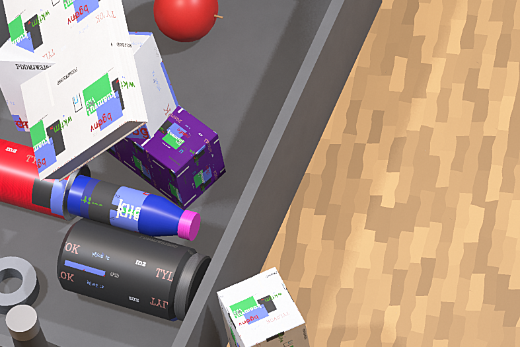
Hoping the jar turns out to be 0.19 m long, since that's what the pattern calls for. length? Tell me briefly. close to 0.15 m
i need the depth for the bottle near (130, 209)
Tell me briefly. The depth is 2.97 m.
